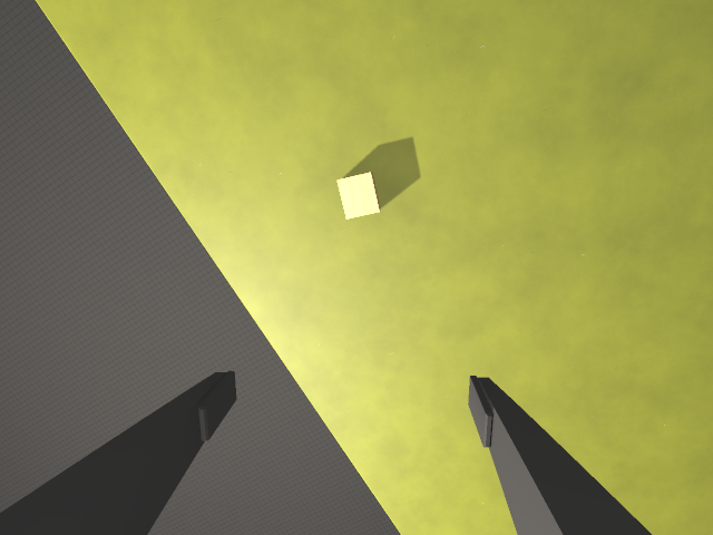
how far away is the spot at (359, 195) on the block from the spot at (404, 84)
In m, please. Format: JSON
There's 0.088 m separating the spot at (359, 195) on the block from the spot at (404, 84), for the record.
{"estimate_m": 0.088}
